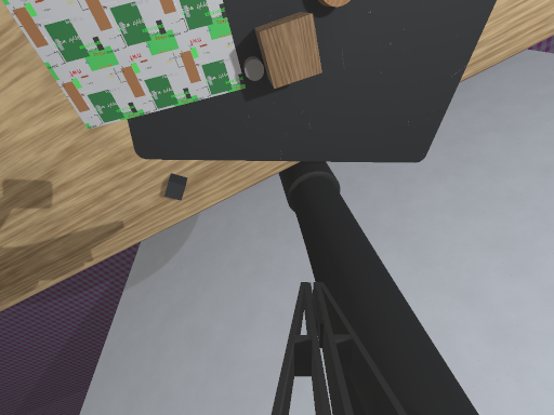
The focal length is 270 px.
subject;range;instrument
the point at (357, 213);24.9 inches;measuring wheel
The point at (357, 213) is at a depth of 24.9 inches.
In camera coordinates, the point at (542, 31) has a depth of 11.5 inches.
